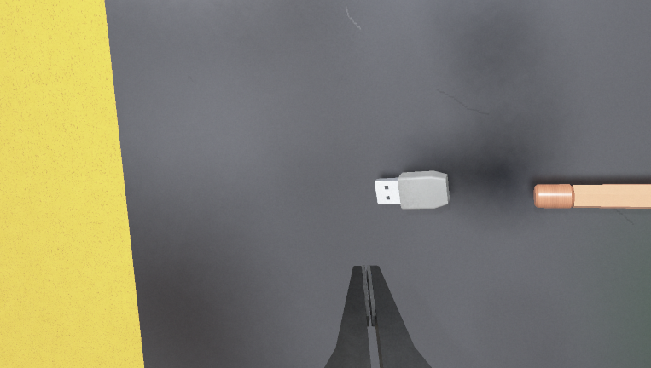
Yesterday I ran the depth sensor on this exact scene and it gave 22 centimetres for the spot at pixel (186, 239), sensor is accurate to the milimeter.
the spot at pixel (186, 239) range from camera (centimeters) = 22
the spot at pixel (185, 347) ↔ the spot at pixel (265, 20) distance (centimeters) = 22.4
